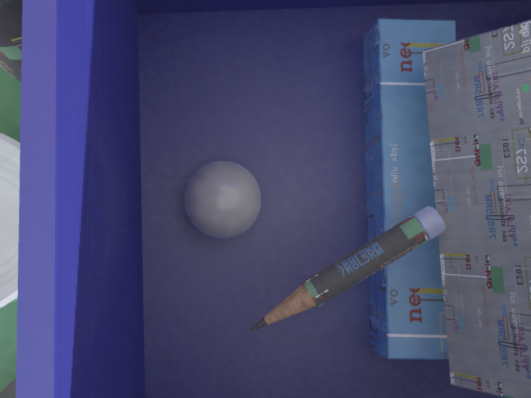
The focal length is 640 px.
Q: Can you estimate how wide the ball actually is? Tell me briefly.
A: For the ball, the width is 41 mm.
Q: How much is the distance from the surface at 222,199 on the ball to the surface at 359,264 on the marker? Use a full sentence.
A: Measured in 3D, the distance from the surface at 222,199 on the ball to the surface at 359,264 on the marker is 78 mm.
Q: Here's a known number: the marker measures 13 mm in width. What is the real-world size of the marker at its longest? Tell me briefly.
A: Along its longest axis, the marker measures 102 mm.
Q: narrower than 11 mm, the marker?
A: No.
